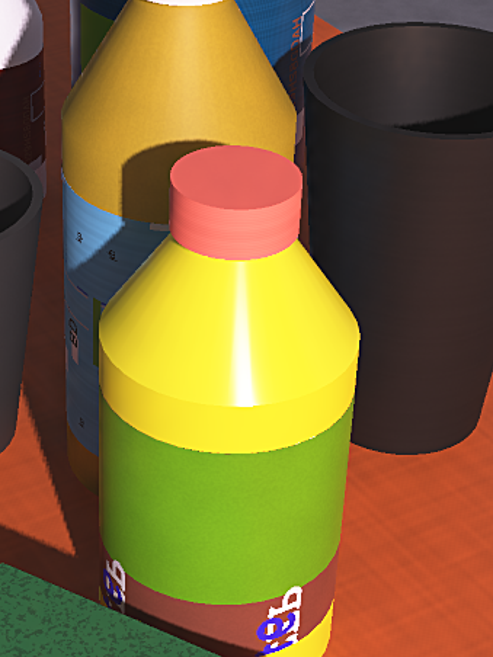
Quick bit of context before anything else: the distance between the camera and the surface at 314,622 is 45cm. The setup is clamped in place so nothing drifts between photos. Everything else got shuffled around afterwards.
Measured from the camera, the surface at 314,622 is 45cm away.
